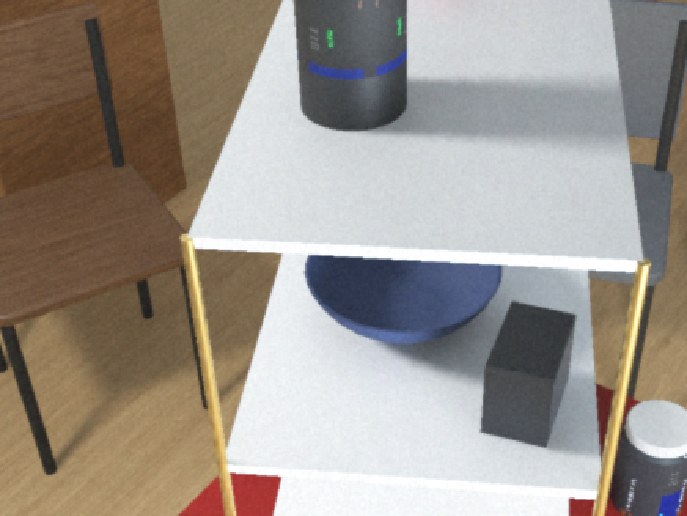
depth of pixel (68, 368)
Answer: 2670 millimetres
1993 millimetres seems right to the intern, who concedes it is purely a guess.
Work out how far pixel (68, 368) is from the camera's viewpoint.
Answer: 2670 millimetres
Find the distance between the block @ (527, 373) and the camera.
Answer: 750 millimetres
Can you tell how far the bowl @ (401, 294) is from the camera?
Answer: 924 millimetres
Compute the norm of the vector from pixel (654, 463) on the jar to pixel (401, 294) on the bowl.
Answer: 422 millimetres
